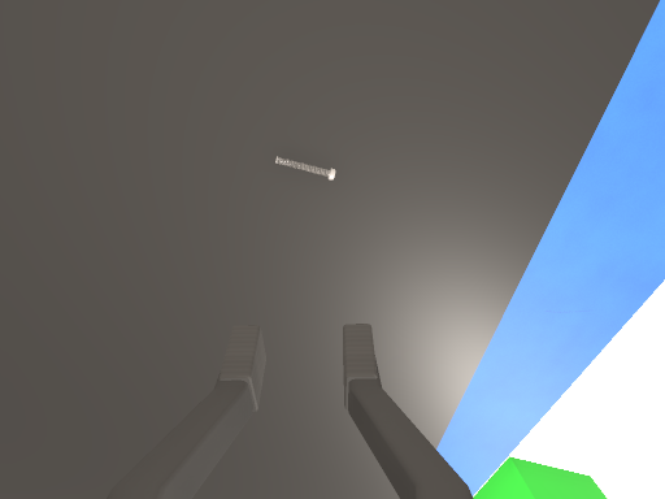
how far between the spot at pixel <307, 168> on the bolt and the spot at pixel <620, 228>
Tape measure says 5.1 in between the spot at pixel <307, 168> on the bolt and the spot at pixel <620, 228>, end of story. 5.1 in.
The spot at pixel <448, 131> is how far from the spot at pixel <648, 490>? 66.2 in.
